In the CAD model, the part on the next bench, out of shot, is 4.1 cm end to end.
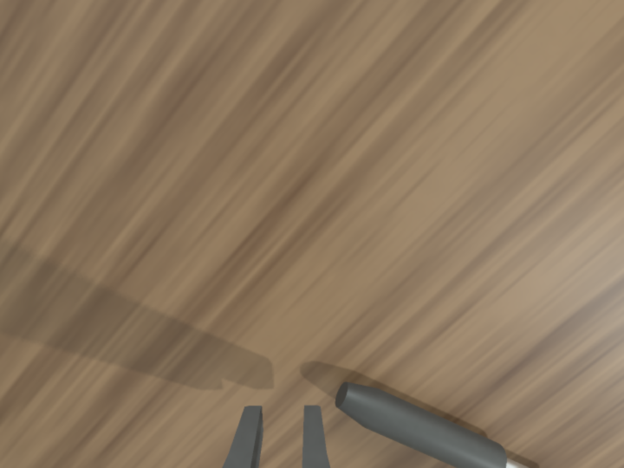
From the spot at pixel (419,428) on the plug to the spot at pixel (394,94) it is 6.4 cm.
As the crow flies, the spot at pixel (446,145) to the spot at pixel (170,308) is 6.1 cm.
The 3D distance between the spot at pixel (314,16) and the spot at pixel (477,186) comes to 4 cm.
